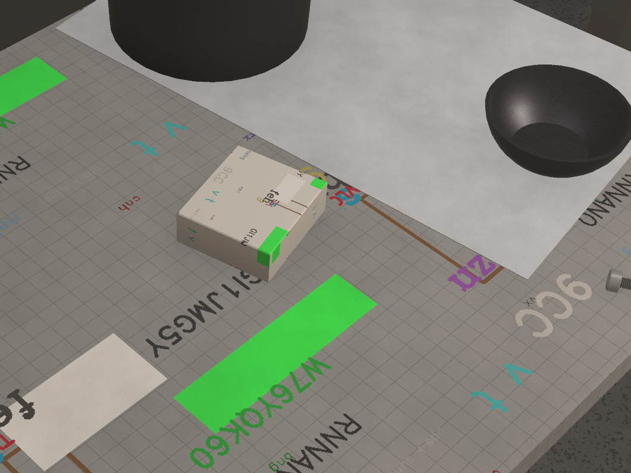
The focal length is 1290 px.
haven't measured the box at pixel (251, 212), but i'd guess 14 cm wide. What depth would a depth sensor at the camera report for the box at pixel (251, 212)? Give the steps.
Physical size ≈ 8.0 cm
Edge pixels: (199, 188), (304, 235)
Size in pixels = √((304 - 199)² + (235 - 188)²) = 115 px
Distance from the camera = focal length × physical size / size in pixels = 1290 × 8.0 / 115 = 89.7 cm
